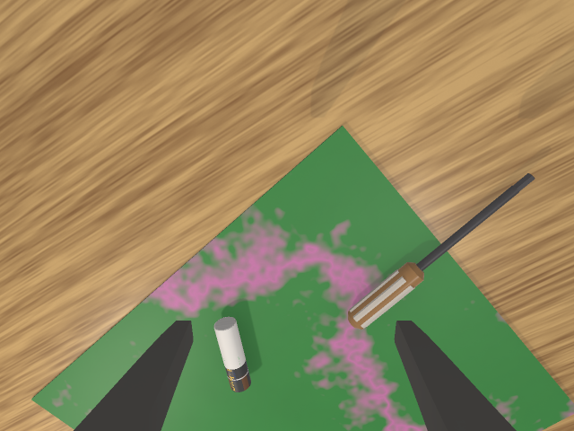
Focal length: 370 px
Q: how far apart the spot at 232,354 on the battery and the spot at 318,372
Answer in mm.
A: 63 millimetres.
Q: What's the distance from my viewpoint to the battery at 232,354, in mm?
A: 232 millimetres.
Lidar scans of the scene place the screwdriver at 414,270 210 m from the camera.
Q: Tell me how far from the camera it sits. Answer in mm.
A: I think there's been a mix-up: it looks like 210 millimetres, not 210 m.
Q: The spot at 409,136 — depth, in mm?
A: 199 millimetres.
